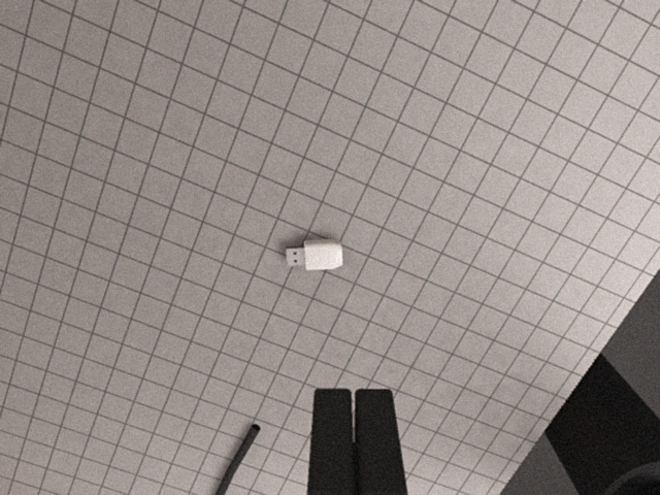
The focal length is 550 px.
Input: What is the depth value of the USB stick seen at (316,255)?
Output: about 13.5 inches
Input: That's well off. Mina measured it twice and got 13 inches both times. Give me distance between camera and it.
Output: 13 inches
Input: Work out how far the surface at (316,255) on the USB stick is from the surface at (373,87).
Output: about 4.1 inches
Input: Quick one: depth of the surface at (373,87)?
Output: about 12 inches
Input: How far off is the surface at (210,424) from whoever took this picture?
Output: about 15.2 inches
